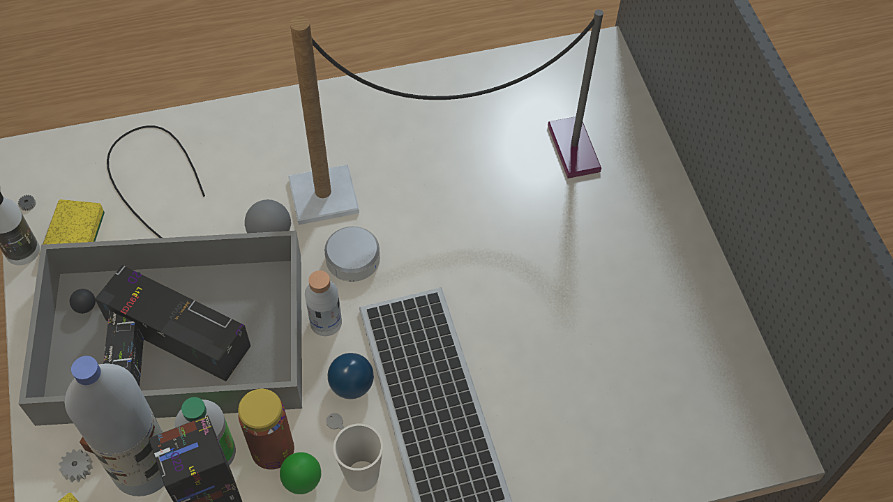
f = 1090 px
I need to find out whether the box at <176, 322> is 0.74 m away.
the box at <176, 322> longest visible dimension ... 0.23 m.
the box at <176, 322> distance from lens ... 1.57 m.
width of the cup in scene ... 0.06 m.
